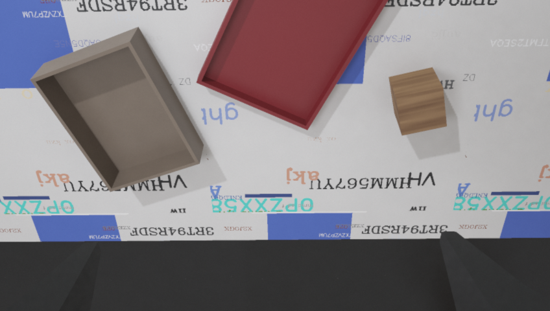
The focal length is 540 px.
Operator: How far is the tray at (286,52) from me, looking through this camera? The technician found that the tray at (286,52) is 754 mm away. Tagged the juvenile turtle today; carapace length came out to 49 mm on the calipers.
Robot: That's 754 mm.
